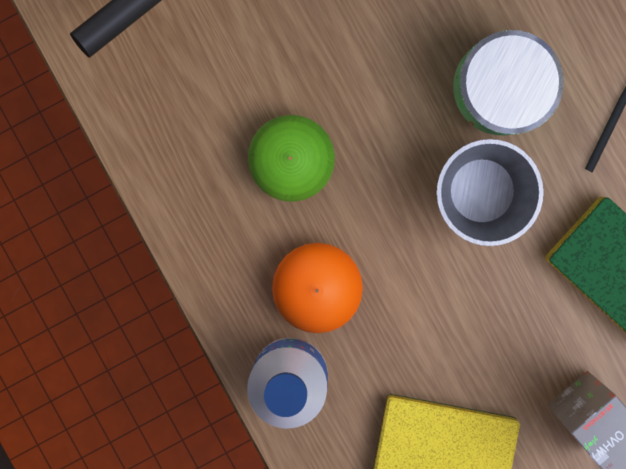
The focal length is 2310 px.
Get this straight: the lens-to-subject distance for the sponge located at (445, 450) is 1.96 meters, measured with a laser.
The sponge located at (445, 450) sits 1.96 meters from the camera.
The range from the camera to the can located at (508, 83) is 1.86 meters.
